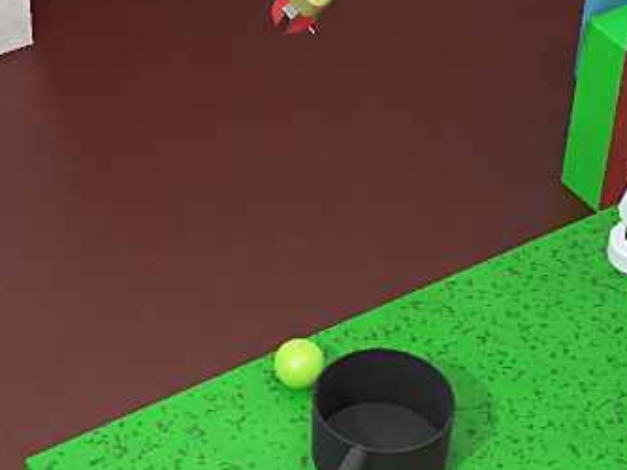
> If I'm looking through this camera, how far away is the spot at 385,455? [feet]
I'd estimate 7.2ft.
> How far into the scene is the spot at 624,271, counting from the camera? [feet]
That's 8.4ft.
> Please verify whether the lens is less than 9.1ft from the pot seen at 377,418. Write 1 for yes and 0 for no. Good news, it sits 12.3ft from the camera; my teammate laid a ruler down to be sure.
0
